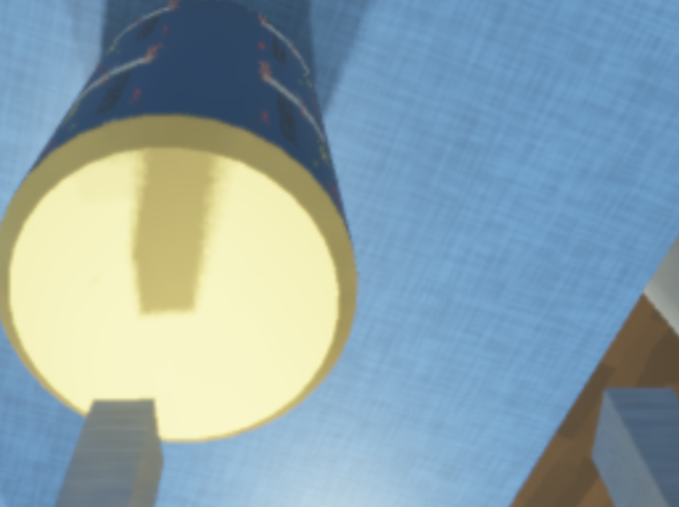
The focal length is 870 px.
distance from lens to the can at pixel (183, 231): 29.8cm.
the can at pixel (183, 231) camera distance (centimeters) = 29.8
